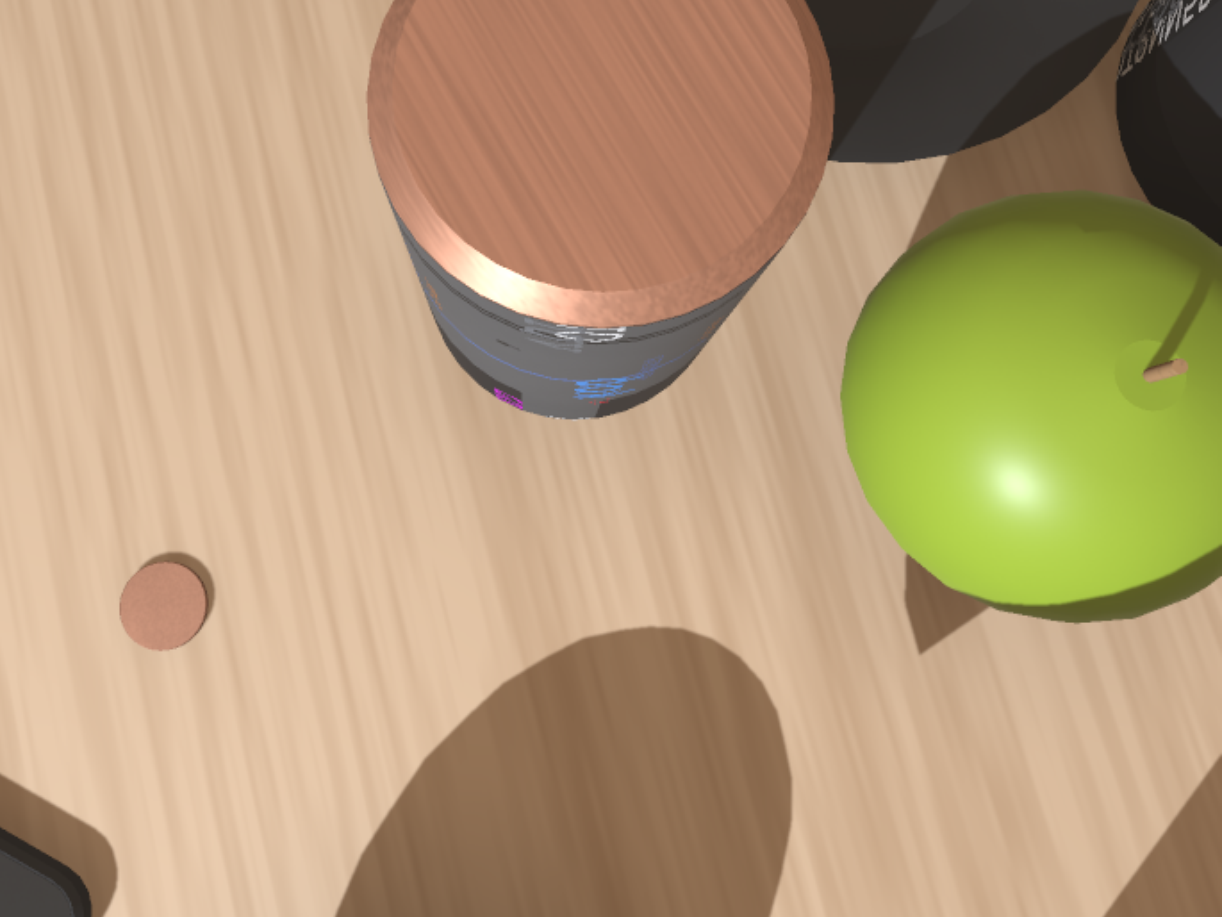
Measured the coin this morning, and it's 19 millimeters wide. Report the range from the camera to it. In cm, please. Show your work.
Actual size = 1.9 cm (your figure)
Opposite edges: (120, 606), (207, 606)
Apparent size = 207 - 120 = 87 px
Focal length ≈ 1300 px
Distance from the camera = focal length * actual size / apparent size = 1300 * 1.9 / 87 = 28.4 cm
